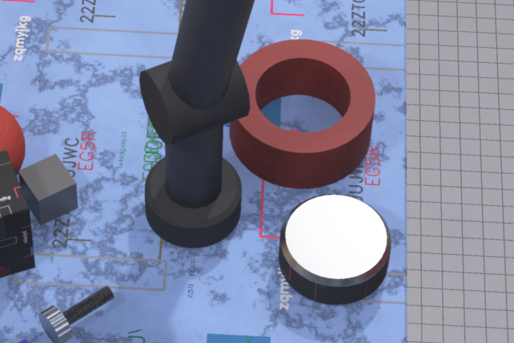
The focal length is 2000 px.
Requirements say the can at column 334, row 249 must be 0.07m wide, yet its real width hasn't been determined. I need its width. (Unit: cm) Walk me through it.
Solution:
Depth ≈ 152.0 cm
Edges: (279, 245), (390, 253)
Span in pixels = √((390 - 279)² + (253 - 245)²) = 111 px
Real span = depth × span in pixels / focal length = 152.0 × 111 / 2000 = 8.4 cm
